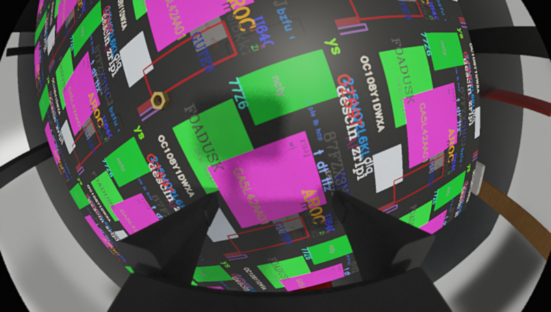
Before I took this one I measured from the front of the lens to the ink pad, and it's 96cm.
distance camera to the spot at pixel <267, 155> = 14cm
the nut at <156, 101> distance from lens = 12cm
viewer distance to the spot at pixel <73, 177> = 15cm
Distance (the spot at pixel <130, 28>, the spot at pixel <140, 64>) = 4cm
